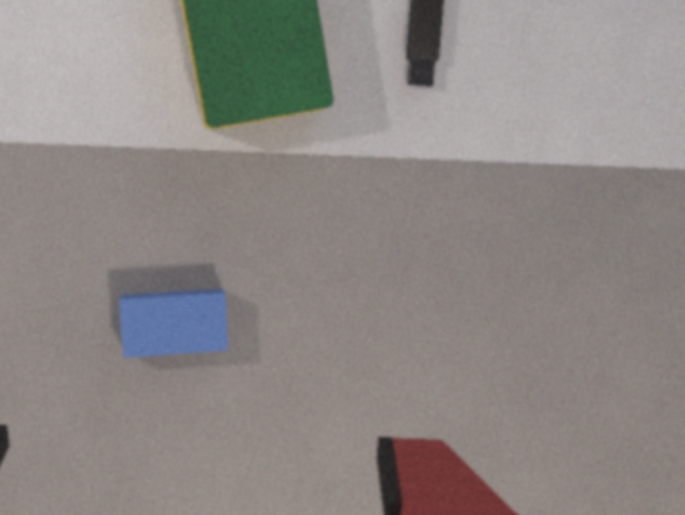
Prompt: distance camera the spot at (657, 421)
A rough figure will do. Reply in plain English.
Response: Approximately 48 centimetres.

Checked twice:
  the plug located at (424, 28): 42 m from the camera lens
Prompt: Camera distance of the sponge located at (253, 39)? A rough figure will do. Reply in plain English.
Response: Maybe 39 centimetres.

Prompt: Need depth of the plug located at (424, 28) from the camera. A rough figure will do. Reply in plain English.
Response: About 42 centimetres, going by the photo. Is 42 m a typo?

